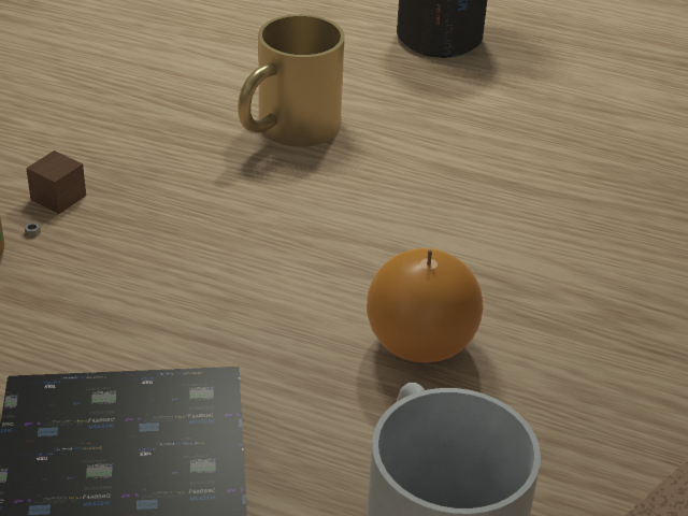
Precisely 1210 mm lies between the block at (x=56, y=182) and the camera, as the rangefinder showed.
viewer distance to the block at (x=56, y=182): 1210 mm.
